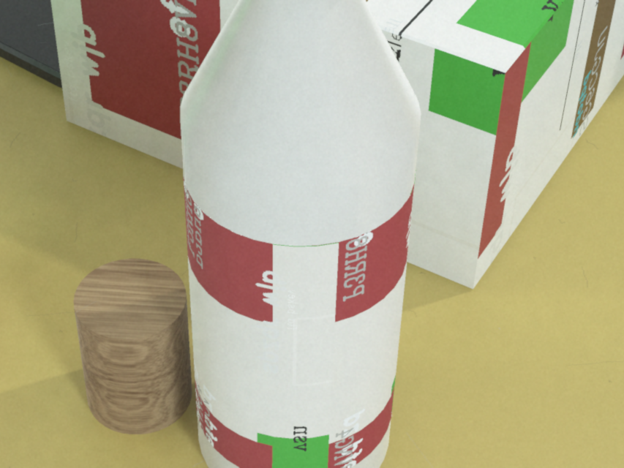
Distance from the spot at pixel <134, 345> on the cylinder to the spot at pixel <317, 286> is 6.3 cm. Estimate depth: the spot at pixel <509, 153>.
Approx. 35.2 cm
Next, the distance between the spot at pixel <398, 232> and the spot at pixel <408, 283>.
Approx. 10.4 cm
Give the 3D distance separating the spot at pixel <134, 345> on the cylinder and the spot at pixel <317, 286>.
6.3 cm
